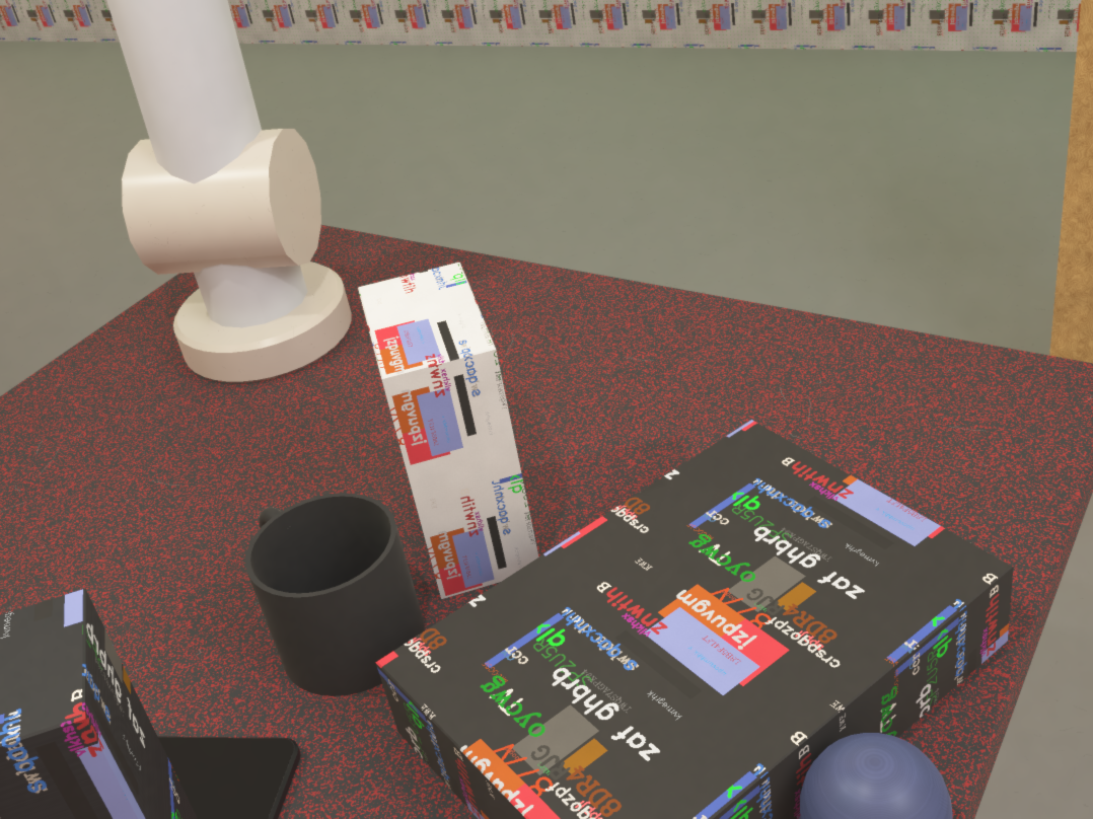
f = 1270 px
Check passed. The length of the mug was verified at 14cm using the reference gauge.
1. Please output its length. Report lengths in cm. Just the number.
14
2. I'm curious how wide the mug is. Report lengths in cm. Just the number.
9.9
